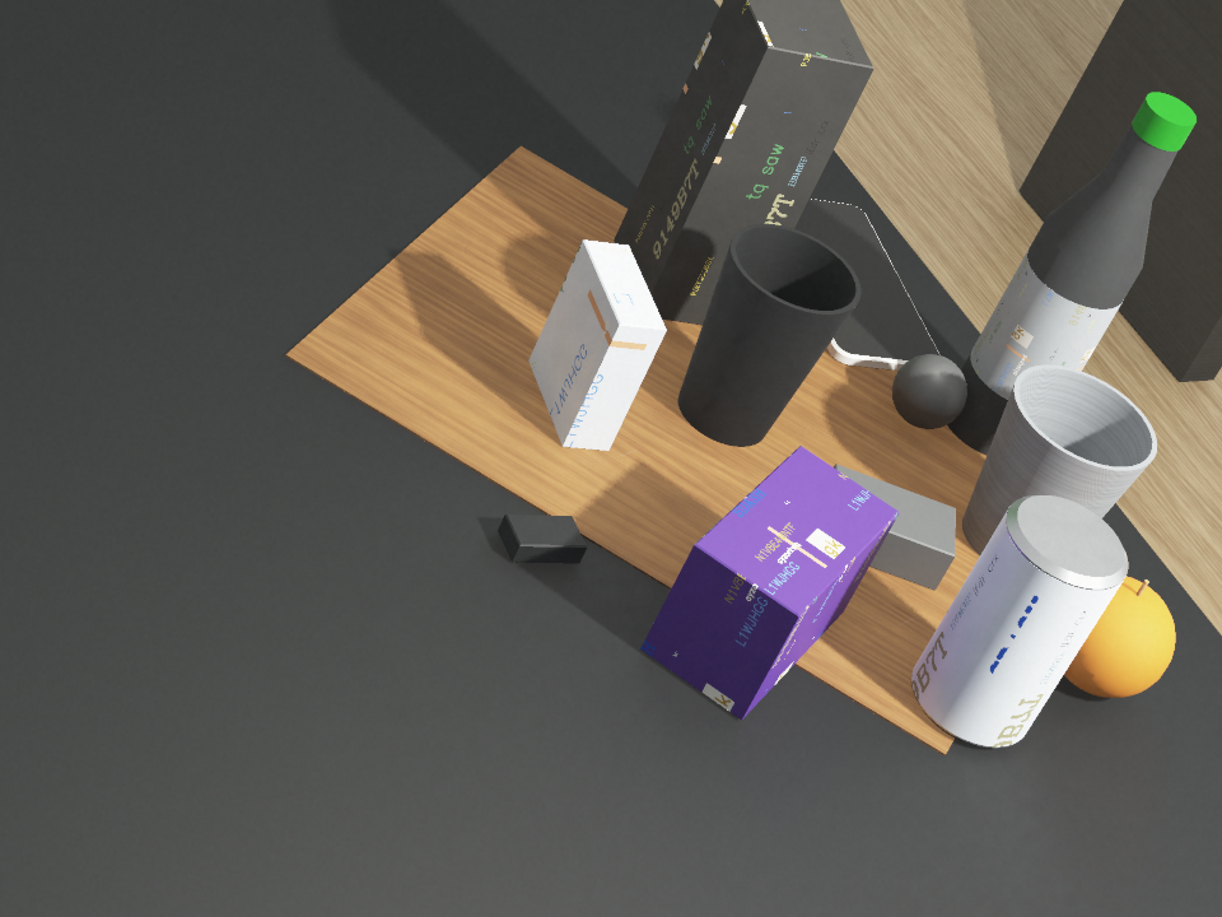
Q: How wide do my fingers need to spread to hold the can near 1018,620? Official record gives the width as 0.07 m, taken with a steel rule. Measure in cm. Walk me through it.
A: True size = 7.0 cm (from the question)
No estimate is needed, so the answer is 7.0 cm.
